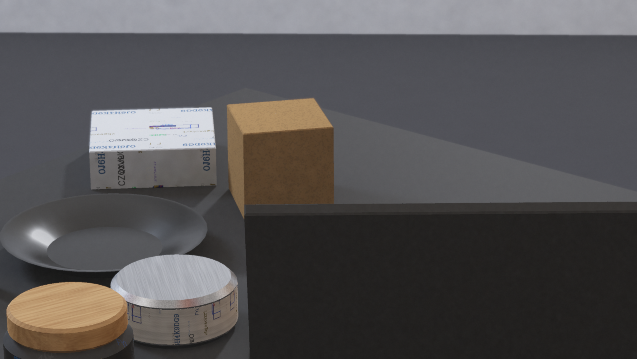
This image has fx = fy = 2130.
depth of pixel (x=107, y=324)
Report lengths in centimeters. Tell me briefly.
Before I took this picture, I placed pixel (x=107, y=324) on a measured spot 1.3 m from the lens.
The distance from the camera to pixel (x=107, y=324) is 130 cm.
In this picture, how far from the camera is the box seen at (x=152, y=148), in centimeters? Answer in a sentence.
The camera depth at the box seen at (x=152, y=148) is 180 cm.
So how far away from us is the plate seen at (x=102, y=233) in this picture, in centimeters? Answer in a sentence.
Along the camera's viewing axis, the plate seen at (x=102, y=233) is 170.6 cm out.
